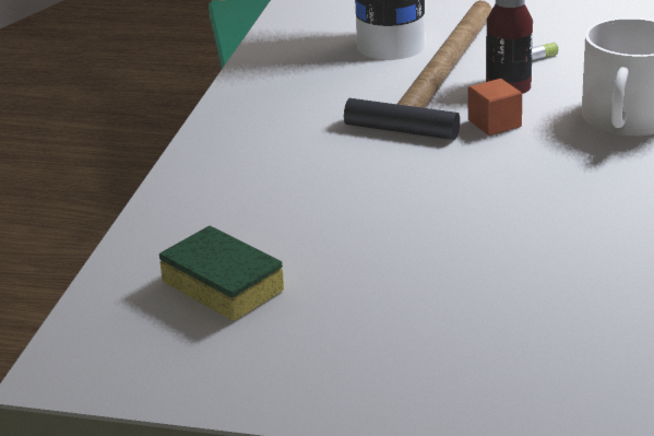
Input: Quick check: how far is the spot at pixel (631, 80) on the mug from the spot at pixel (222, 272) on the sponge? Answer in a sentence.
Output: The straight-line distance between the spot at pixel (631, 80) on the mug and the spot at pixel (222, 272) on the sponge is 44 cm.
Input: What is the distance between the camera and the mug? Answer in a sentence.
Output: The range from the camera to the mug is 121 cm.
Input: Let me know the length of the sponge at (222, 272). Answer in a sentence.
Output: The overall length of the sponge at (222, 272) works out to 9 cm.
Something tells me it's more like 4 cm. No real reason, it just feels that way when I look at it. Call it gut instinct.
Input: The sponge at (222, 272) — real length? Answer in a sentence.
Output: The overall length of the sponge at (222, 272) works out to 9 cm.
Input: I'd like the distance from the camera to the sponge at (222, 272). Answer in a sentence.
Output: The distance from the camera to the sponge at (222, 272) is 100 cm.
